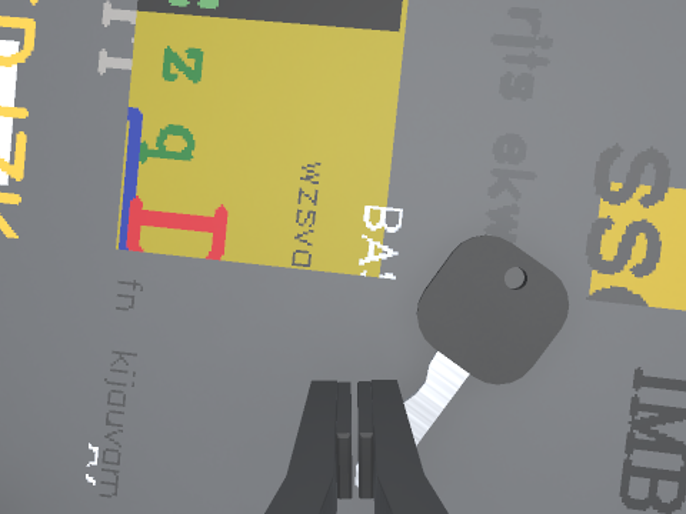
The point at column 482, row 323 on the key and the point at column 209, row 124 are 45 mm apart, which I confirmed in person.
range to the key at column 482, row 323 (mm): 81
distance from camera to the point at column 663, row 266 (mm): 81
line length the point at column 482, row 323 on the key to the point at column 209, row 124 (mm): 45
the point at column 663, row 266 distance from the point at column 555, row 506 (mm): 35
